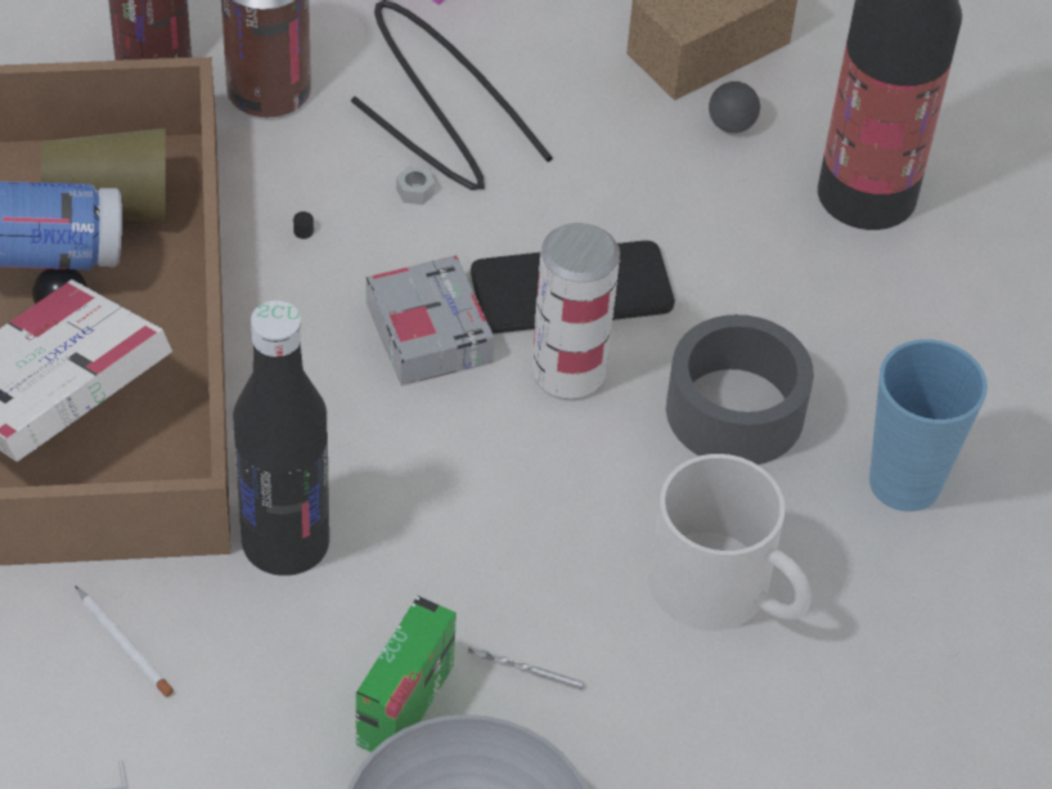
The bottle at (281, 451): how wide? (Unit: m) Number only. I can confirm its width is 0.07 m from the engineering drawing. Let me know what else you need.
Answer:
0.07
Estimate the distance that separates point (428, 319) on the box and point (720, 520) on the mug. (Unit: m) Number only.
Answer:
0.31
